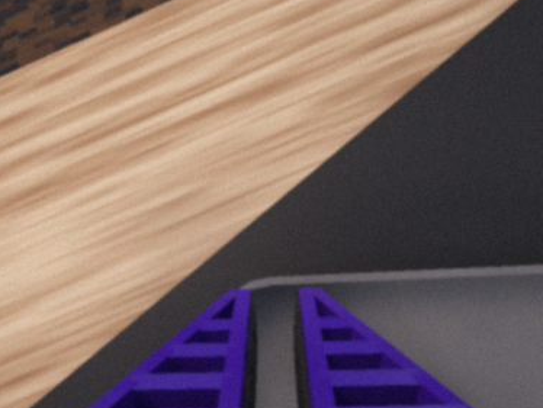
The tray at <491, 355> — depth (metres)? 0.121
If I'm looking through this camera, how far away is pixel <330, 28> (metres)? 0.156
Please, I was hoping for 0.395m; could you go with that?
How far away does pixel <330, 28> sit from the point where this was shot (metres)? 0.156
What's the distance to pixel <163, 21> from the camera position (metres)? 0.165
